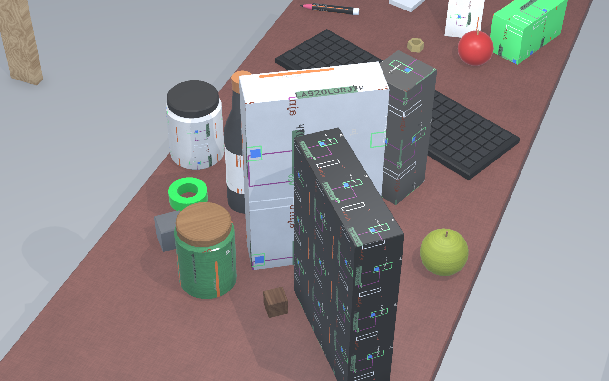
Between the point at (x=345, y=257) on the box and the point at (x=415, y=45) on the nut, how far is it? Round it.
78 cm
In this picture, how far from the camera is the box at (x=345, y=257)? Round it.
117 cm
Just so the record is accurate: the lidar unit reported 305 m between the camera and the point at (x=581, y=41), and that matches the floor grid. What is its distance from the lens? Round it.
305 m can't be right. It looks like about 305 cm.
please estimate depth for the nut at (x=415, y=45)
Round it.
186 cm
